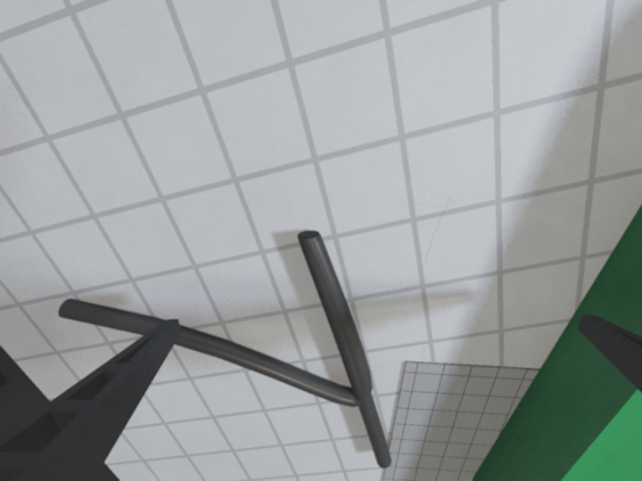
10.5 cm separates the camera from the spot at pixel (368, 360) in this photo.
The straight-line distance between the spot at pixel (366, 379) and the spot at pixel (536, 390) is 5.9 cm.
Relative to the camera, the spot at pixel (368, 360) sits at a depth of 10.5 cm.
